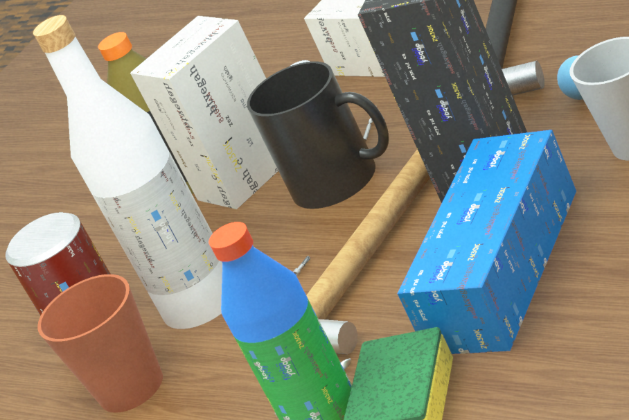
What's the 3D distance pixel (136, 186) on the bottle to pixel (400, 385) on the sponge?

0.31 metres

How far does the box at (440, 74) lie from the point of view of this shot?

1.54 metres

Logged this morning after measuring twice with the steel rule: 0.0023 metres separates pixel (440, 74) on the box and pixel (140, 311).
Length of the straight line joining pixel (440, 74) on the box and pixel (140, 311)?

That 0.0023 metres doesn't fit this picture. I'd estimate 0.37 metres.

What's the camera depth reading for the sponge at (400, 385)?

1.38 metres

